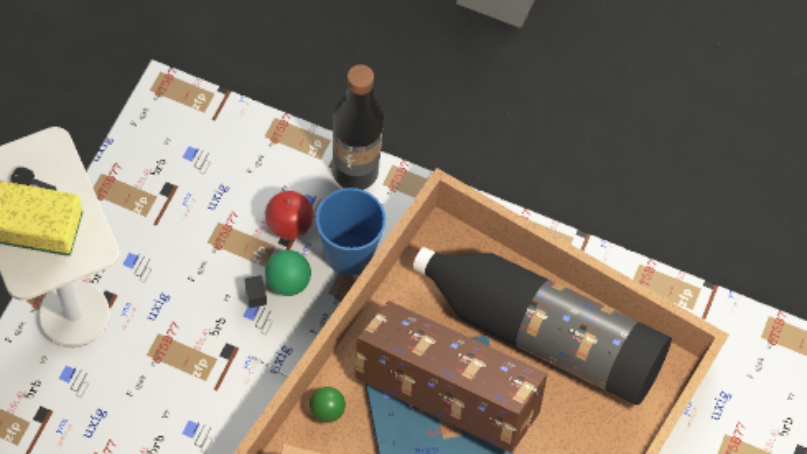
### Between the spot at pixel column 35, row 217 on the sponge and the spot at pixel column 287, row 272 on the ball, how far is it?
38 centimetres

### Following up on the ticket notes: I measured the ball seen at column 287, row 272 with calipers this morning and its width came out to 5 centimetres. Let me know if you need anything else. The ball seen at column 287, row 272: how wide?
5 centimetres

